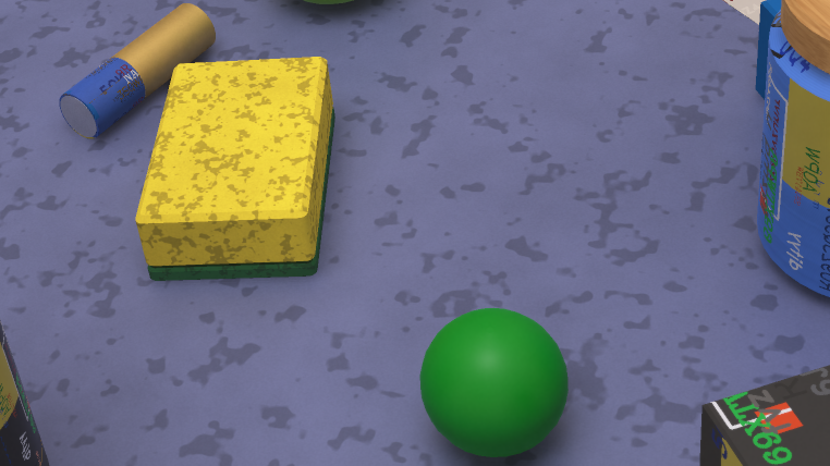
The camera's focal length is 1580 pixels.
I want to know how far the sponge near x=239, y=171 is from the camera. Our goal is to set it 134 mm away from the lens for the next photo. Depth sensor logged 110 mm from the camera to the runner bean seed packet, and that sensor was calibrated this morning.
538 mm.

